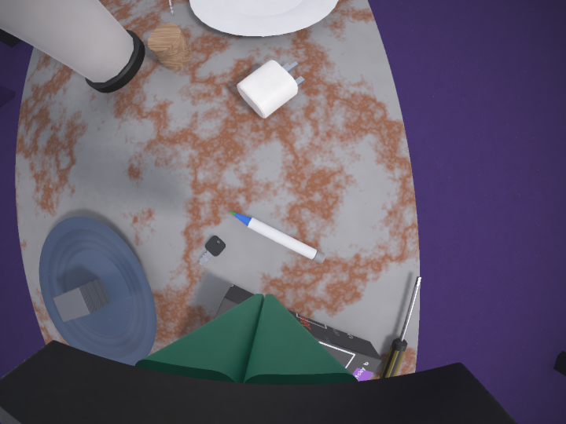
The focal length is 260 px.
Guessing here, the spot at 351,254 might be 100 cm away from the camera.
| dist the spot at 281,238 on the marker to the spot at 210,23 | 26.3 cm |
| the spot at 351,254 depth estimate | 27.1 cm |
